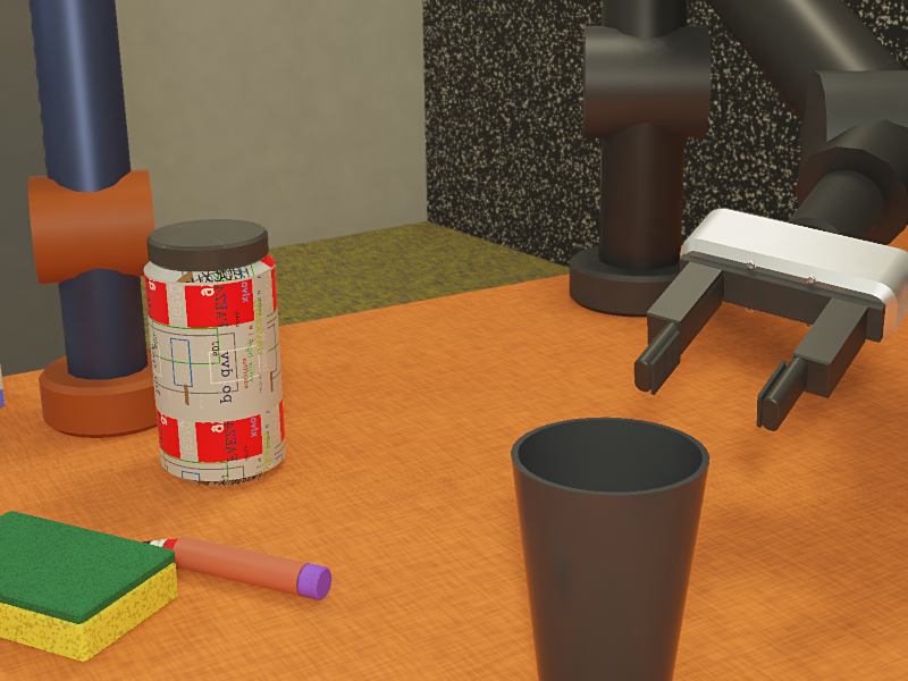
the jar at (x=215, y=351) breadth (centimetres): 7.5
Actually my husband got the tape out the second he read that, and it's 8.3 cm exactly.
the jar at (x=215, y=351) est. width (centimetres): 8.3
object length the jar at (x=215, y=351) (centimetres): 17.7
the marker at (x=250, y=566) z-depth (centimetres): 78.3
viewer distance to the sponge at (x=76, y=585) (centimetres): 73.4
